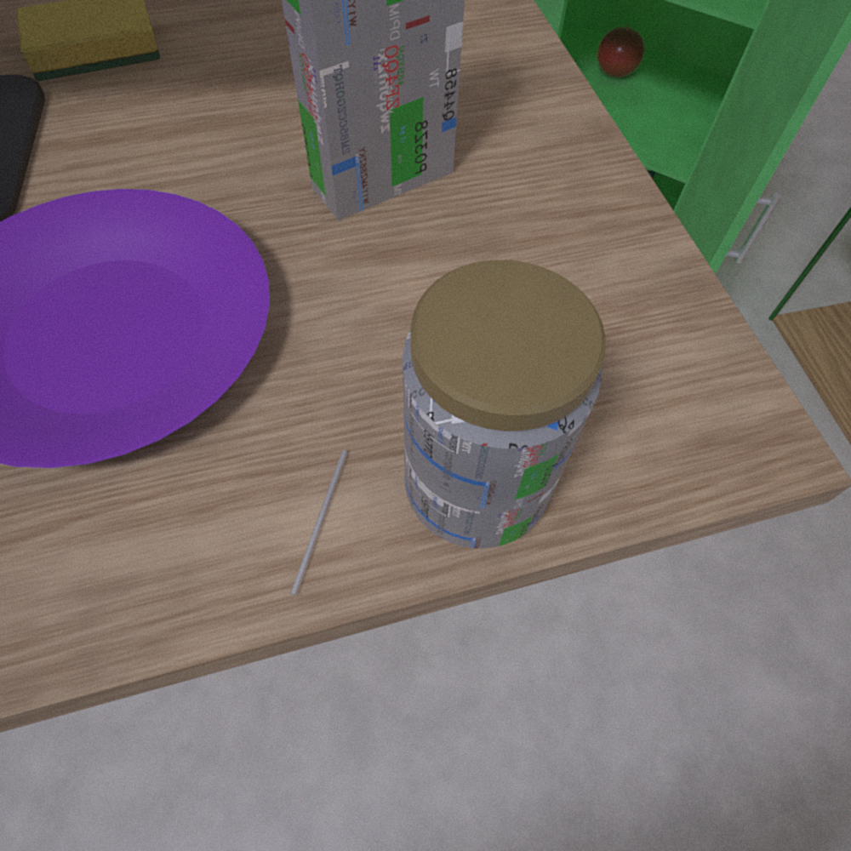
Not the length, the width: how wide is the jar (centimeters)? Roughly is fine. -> 7
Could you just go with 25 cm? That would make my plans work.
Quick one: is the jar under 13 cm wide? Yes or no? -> yes
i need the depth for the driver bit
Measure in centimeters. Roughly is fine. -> 33
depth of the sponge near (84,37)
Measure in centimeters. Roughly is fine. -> 51
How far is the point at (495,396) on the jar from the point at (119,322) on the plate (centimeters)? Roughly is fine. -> 28
